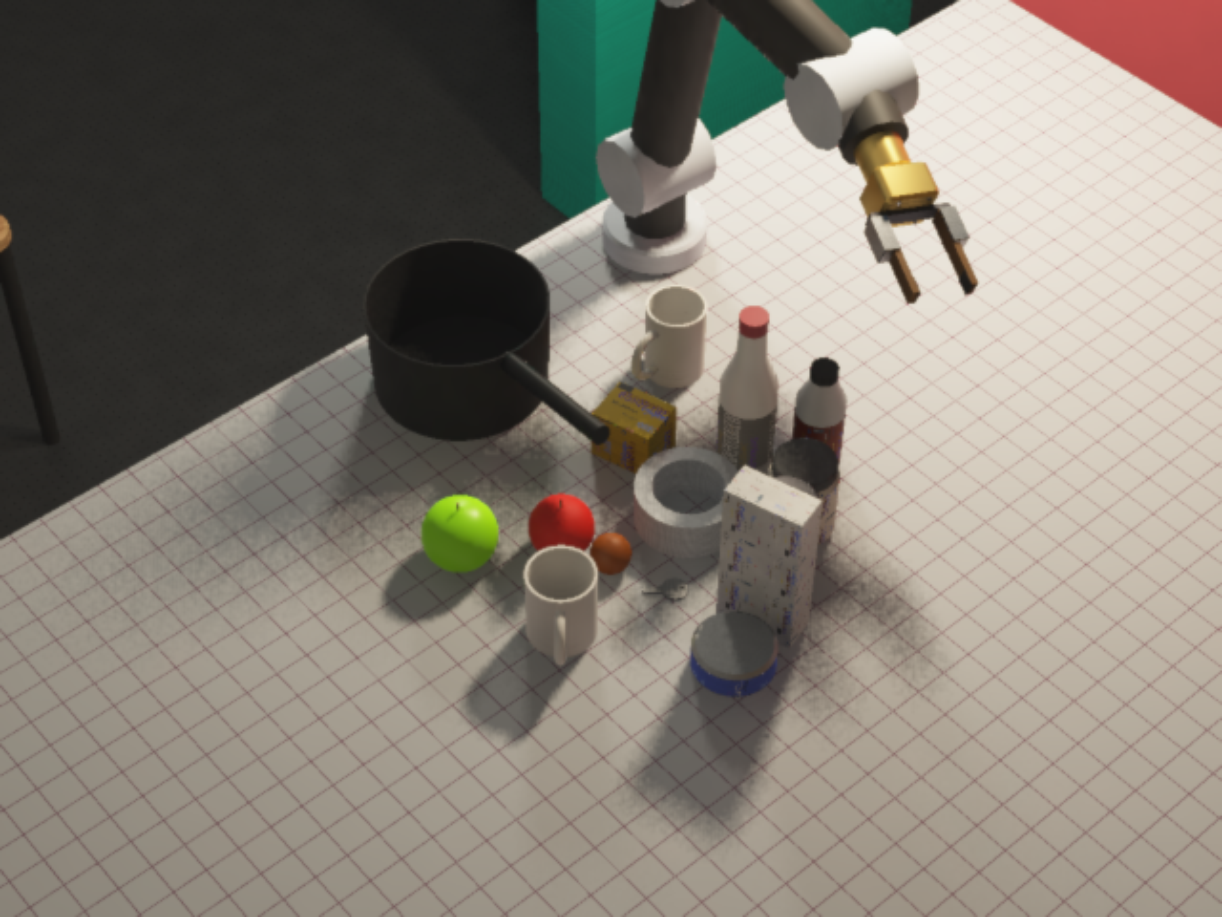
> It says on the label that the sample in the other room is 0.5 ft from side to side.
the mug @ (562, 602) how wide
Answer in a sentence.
Width-wise, the mug @ (562, 602) comes in at 0.2 ft.
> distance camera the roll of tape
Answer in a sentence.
The roll of tape has a depth from the camera of 7.5 ft.
